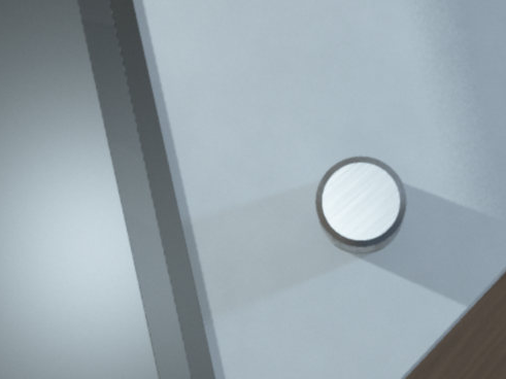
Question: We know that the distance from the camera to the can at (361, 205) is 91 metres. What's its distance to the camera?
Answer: 91 metres can't be right. It looks like about 1.81 metres.

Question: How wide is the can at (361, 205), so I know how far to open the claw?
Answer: Roughly 0.05 metres.

